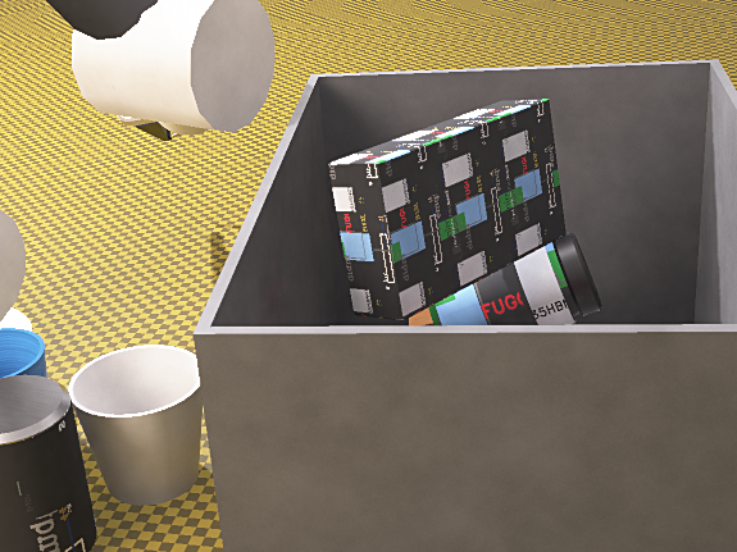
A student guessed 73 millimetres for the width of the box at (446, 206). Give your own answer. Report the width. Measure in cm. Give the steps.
Distance from the camera ≈ 71.6 cm
Opposite edges: (423, 130), (477, 279)
Size in pixels = √((477 - 423)² + (279 - 130)²) = 158 px
Focal length ≈ 1190 px
Physical size = distance from the camera · size in pixels / focal length = 71.6 · 158 / 1190 = 9.5 cm
